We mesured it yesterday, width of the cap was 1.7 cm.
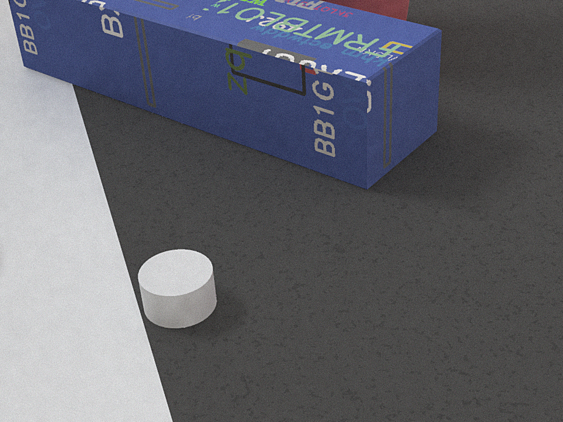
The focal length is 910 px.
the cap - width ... 1.7 cm
